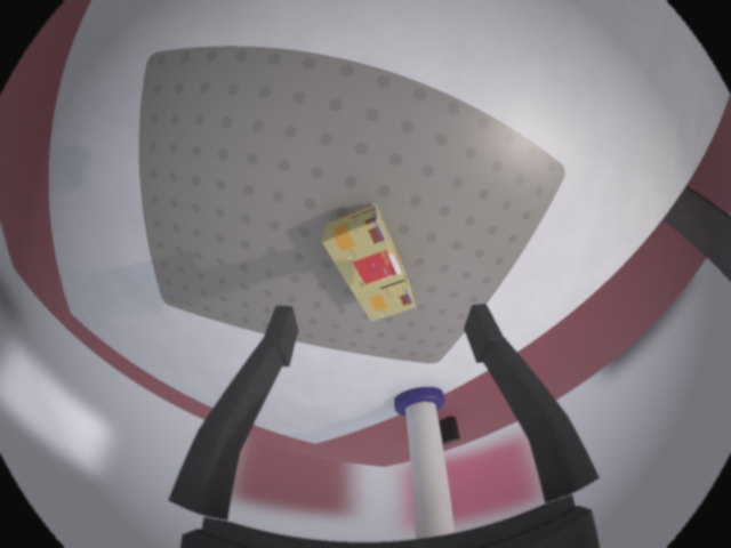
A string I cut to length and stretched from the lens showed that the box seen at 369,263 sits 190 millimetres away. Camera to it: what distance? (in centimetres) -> 19
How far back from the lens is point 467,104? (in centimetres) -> 14.6
